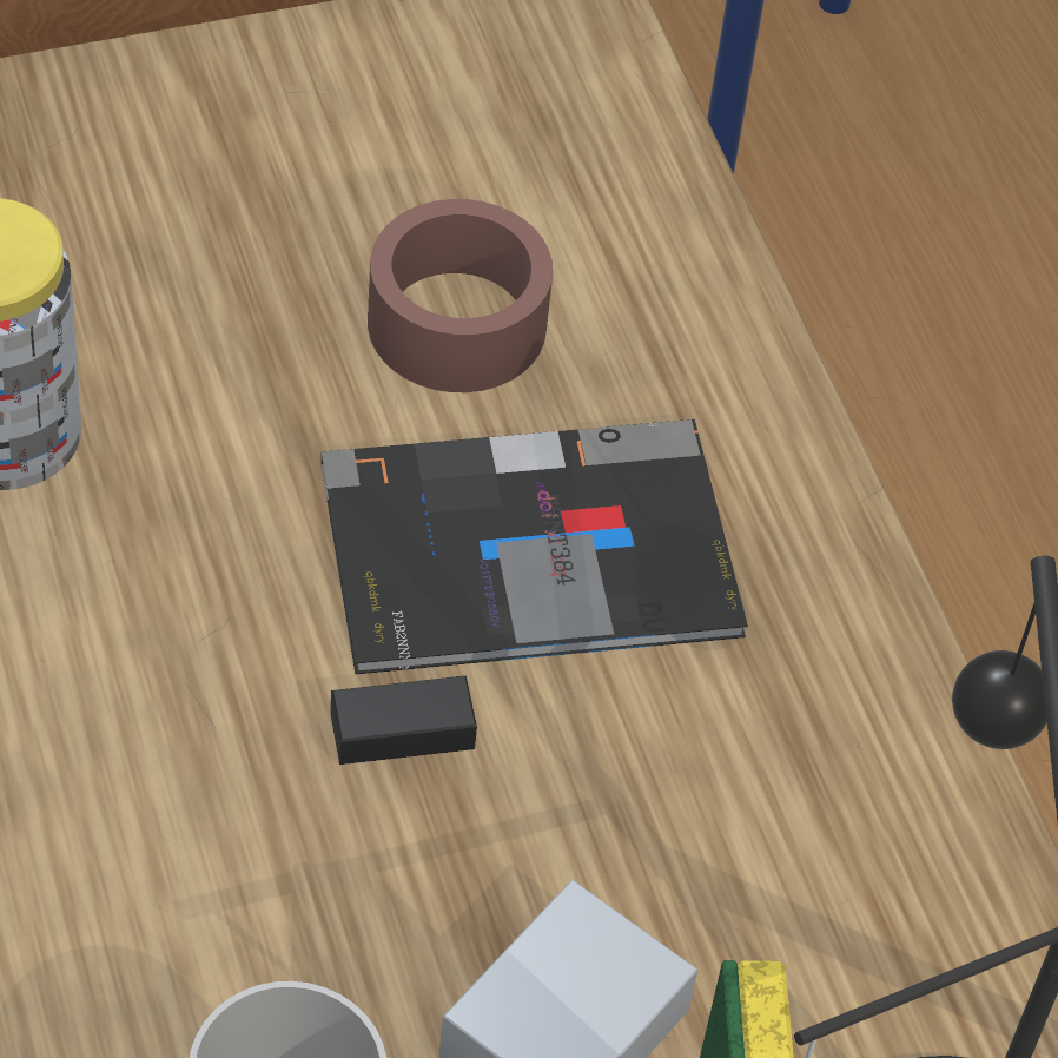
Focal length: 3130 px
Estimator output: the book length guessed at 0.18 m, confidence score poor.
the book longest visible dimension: 0.2 m
